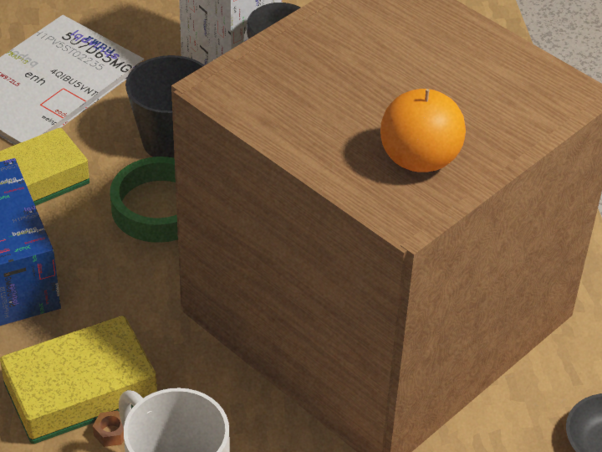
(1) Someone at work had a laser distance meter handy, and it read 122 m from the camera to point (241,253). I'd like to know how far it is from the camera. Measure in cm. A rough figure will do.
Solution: That 122 m doesn't fit this picture. I'd estimate 122 centimetres.
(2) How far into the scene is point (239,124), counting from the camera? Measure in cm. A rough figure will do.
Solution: About 114 centimetres
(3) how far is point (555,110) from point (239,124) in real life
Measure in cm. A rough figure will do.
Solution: About 24 centimetres
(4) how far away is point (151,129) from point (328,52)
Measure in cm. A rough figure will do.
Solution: About 30 centimetres
